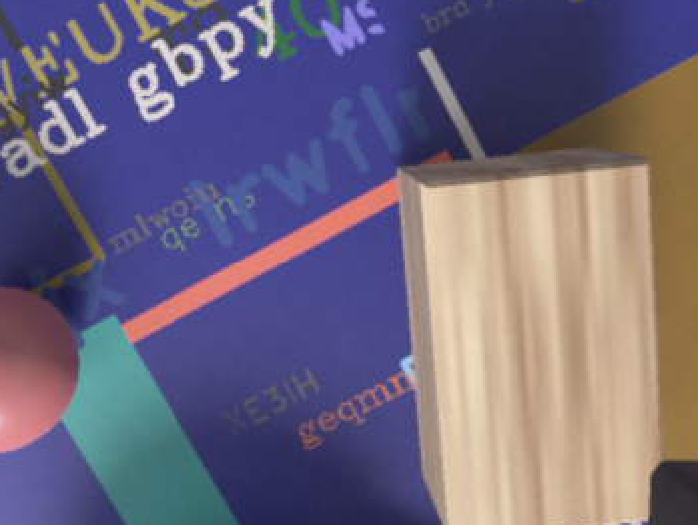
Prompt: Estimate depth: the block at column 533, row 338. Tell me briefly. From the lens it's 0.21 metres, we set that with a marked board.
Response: It's 0.21 metres, as stated.

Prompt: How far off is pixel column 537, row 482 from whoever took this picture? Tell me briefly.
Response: The depth is 0.219 metres.

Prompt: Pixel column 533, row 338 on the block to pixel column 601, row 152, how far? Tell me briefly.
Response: It comes to 0.054 metres.

